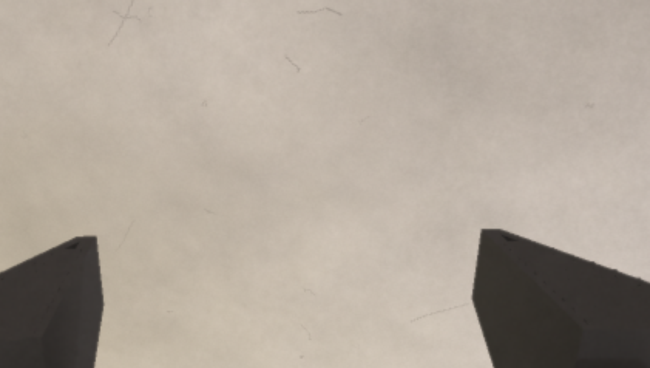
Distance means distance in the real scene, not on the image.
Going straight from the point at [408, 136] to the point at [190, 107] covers 3 in.
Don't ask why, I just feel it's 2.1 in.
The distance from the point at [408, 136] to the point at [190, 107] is 3 in.
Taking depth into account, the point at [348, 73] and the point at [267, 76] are 1.1 in apart.
